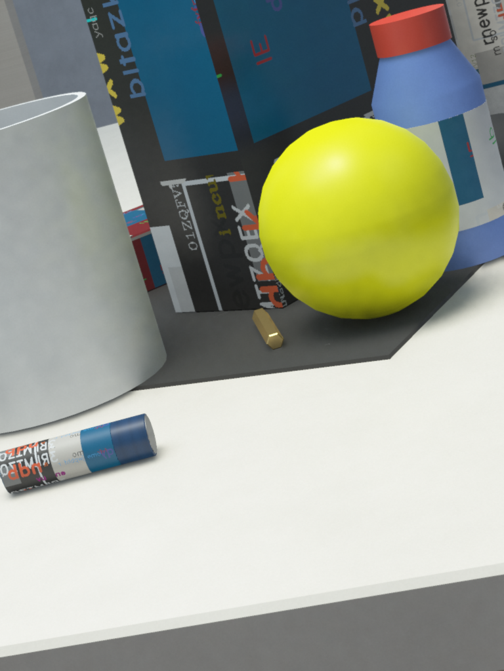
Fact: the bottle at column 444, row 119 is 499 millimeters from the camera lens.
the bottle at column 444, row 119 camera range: 499 millimeters
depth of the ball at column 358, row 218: 451 millimeters
